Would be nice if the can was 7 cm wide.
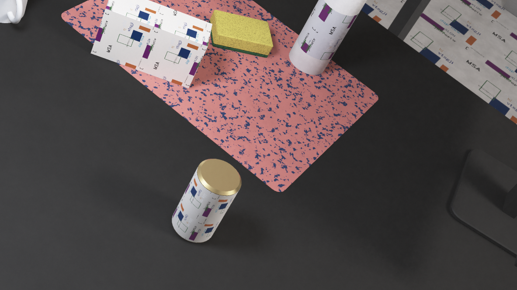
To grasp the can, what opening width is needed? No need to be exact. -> roughly 6 cm
